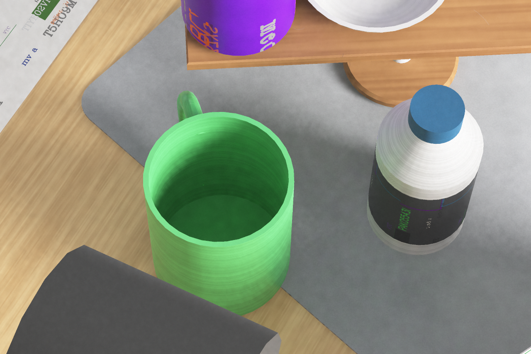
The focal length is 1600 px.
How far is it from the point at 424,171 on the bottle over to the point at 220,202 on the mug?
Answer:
0.151 metres
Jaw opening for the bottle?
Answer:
0.059 metres
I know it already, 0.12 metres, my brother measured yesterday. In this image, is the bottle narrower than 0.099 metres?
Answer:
no
